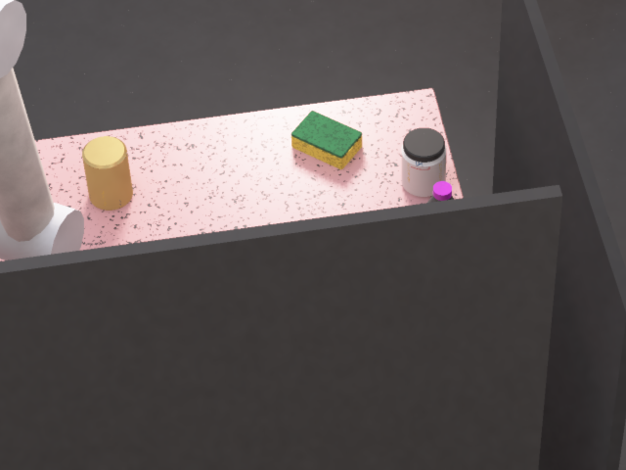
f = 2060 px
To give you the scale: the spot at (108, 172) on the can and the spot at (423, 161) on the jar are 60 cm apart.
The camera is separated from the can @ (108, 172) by 393 cm.
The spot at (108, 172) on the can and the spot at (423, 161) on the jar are 60 cm apart.
